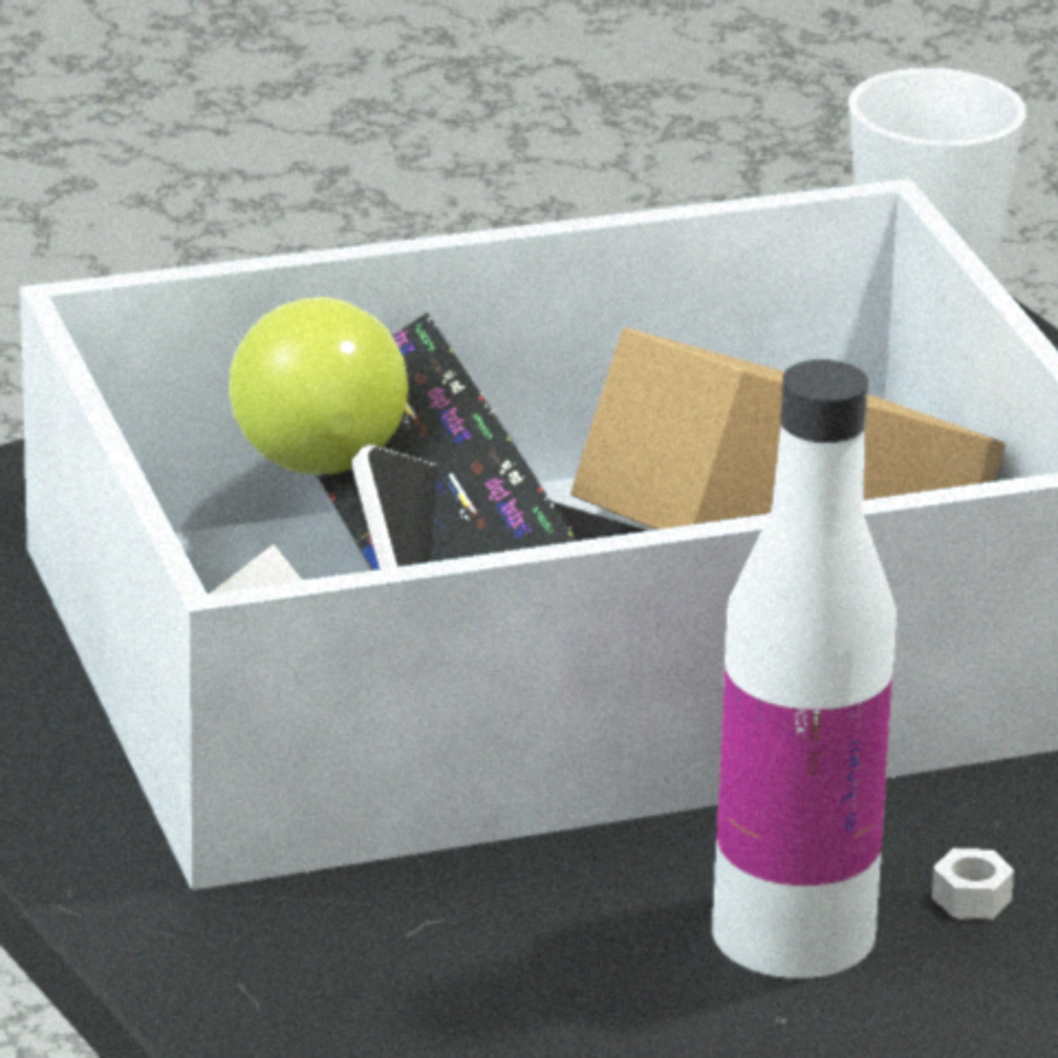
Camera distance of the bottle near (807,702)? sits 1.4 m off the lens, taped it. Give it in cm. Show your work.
Distance from the camera = 140.0 cm, as given
There's nothing to calculate: the depth is 140.0 cm.
